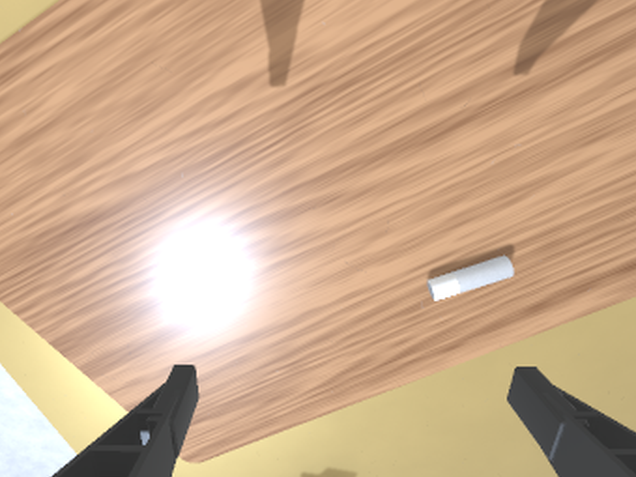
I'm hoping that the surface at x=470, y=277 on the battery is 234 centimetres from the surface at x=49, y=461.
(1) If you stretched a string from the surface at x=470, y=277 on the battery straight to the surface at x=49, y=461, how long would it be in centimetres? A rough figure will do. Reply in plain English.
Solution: Roughly 187 centimetres.
